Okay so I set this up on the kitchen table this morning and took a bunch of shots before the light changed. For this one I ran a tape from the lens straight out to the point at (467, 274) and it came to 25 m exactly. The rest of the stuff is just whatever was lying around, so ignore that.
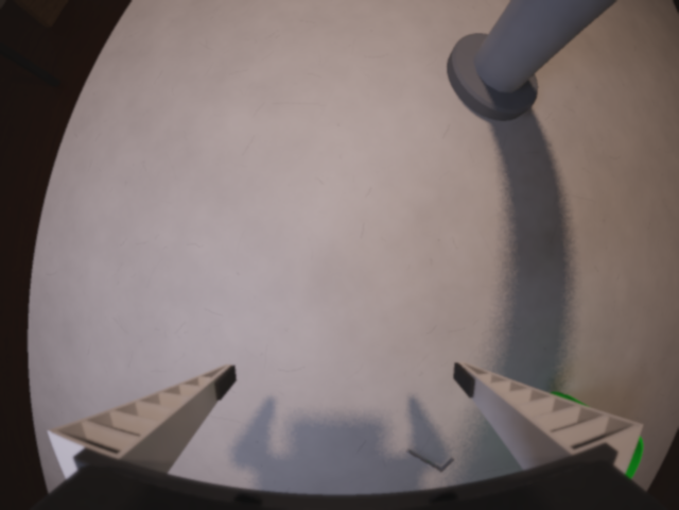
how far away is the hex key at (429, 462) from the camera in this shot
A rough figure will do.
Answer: About 24 cm.
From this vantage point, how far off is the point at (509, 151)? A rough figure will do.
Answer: Maybe 25 cm.
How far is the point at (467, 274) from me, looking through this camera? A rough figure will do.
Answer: That 25 m doesn't fit this picture. I'd estimate 25 cm.
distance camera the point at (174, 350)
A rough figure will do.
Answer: About 24 cm from the camera.
